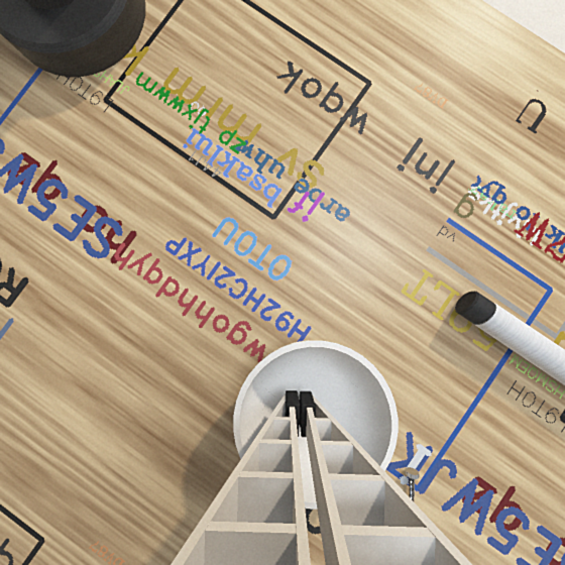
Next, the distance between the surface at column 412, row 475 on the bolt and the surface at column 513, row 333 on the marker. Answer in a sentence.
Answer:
It's about 3.8 in.
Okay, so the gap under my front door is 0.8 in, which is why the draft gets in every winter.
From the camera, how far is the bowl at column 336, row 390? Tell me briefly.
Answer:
6.2 in from the camera.
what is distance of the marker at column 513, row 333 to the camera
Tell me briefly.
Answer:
5.8 in or so.
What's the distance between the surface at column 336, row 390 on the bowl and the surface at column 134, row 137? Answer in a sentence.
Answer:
My estimate is 7.9 in.
